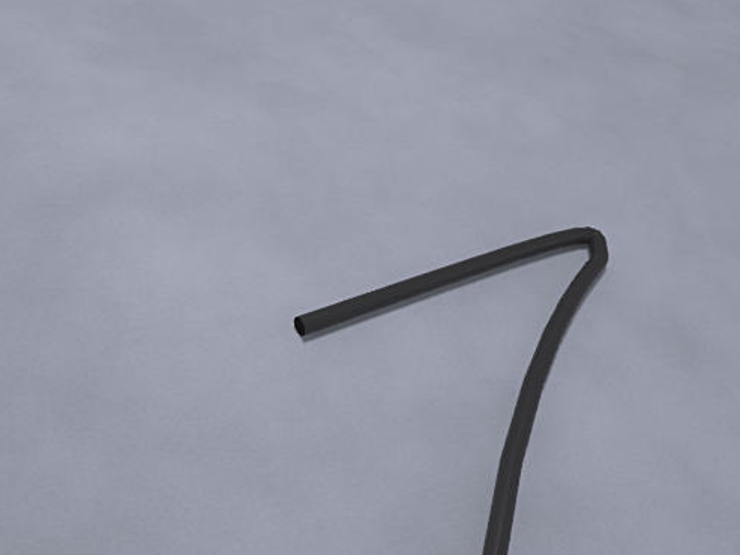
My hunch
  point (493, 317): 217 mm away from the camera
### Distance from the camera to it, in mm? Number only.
235

